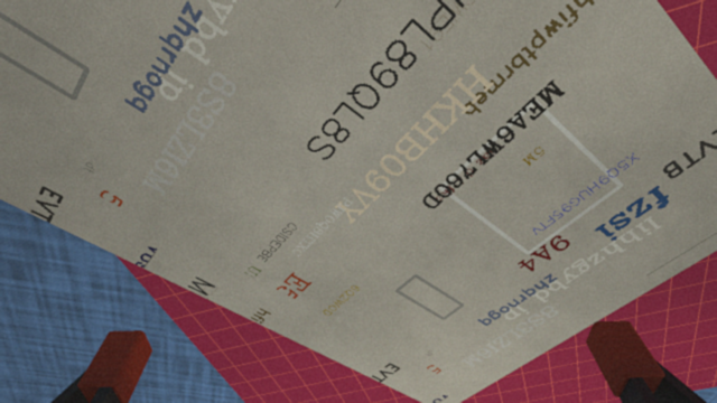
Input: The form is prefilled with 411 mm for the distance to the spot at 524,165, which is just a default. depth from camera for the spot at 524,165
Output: 170 mm from the camera.
